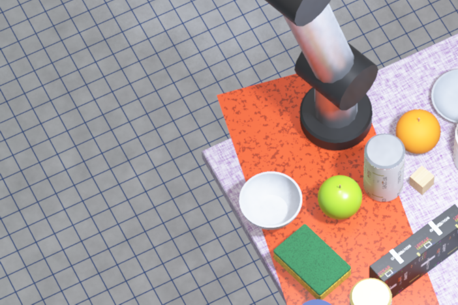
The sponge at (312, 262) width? 0.08 metres
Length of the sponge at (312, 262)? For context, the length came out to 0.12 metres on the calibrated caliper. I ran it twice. 0.12 metres
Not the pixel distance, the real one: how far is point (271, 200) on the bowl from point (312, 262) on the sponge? 0.15 metres
